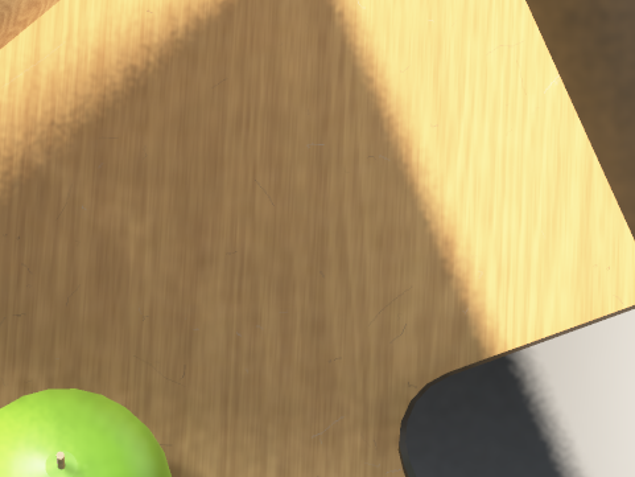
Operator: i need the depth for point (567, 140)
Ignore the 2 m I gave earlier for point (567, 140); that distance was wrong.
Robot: Roughly 1.43 m
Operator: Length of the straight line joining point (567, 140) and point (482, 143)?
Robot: Roughly 0.03 m
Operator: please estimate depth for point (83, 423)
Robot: Roughly 1.32 m
